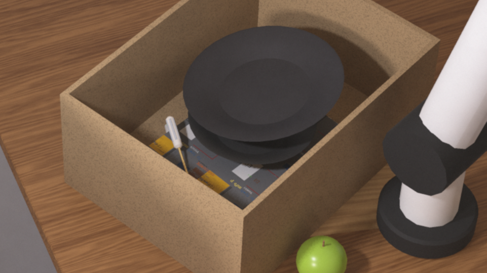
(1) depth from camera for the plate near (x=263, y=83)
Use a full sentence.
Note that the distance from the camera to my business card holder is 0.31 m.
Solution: Relative to the camera, the plate near (x=263, y=83) sits at a depth of 2.3 m.
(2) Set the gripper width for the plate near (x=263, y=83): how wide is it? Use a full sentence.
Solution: In reality, the plate near (x=263, y=83) is 0.2 m wide.
